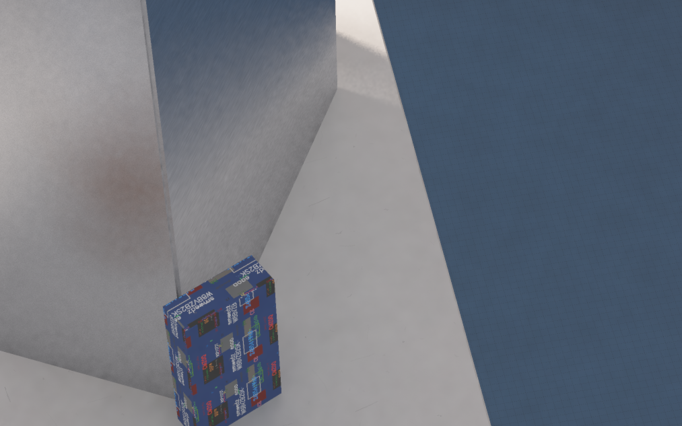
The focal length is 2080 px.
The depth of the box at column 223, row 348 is 1.93 meters.
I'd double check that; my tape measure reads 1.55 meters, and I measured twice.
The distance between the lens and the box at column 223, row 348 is 1.55 meters.
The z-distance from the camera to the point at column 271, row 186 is 1.71 meters.
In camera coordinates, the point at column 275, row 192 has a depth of 1.73 meters.
